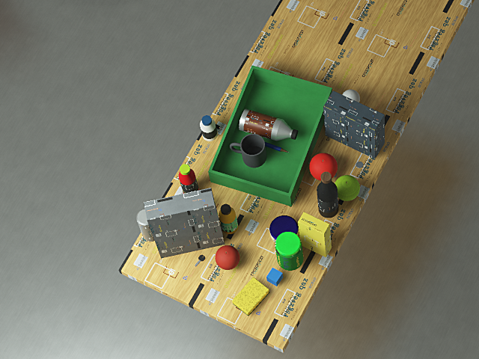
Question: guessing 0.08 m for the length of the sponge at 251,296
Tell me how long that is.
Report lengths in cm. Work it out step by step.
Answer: Depth ≈ 418.6 cm
Edges: (239, 308), (262, 283)
Span in the image = √((262 − 239)² + (308 − 283)²) = 34 px
Focal length ≈ 1450 px
Actual span = depth × span in the image / focal length = 418.6 × 34 / 1450 = 9.8 cm
